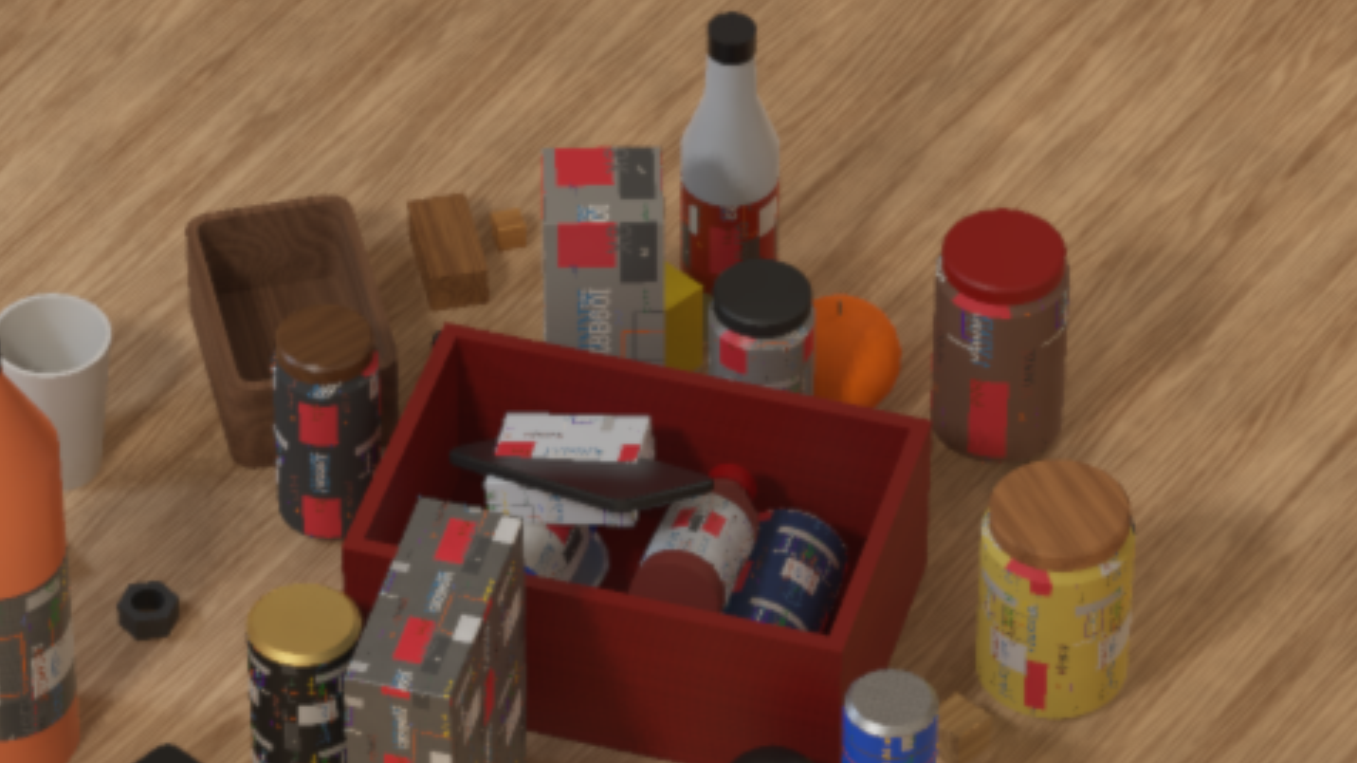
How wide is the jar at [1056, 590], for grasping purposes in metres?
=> I'd say 0.09 meters.
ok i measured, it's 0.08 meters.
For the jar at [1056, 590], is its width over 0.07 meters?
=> yes
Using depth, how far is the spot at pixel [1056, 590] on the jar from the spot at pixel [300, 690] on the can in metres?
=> I get 0.4 meters.
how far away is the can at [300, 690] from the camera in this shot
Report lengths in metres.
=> The camera is 4.03 meters from the can at [300, 690].
